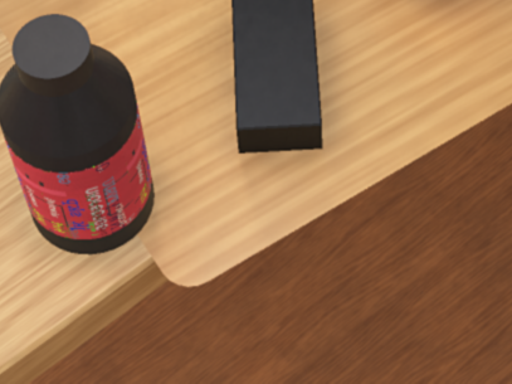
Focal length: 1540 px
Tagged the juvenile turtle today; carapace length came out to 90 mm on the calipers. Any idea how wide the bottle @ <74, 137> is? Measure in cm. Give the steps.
Distance ≈ 62.5 cm
Edge pixels: (10, 155), (139, 112)
Apparent size = sqrt((139 - 10)^2 + (155 - 112)^2) = 136 px
True size = distance * apparent size / focal length = 62.5 * 136 / 1540 = 5.5 cm
